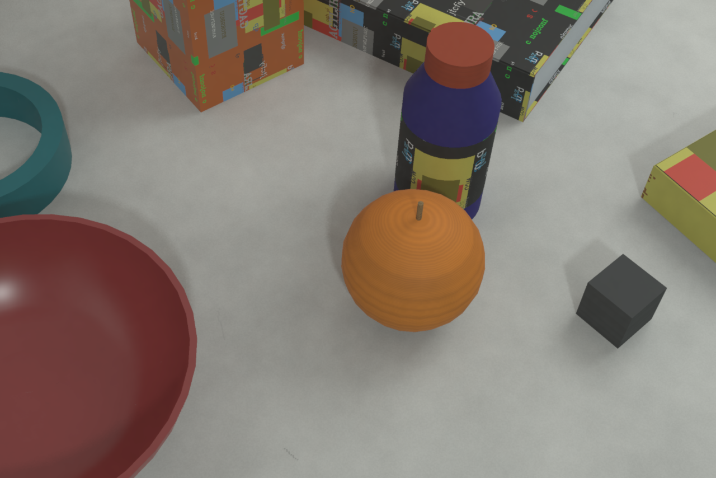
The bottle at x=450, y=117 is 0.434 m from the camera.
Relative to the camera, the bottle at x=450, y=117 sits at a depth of 0.434 m.
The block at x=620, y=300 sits 0.439 m from the camera.
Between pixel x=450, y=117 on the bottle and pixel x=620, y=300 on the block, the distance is 0.114 m.
